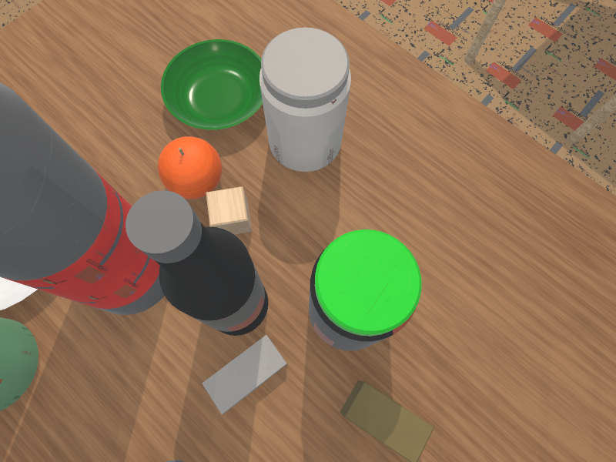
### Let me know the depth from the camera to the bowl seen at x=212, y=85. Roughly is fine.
19 inches

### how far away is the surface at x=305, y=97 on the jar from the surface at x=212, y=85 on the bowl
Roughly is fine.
8 inches

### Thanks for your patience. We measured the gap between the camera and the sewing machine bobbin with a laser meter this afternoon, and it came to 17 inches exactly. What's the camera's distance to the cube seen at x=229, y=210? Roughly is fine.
16 inches

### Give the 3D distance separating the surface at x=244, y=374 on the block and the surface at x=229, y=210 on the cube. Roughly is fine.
6 inches

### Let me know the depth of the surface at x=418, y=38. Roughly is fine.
52 inches

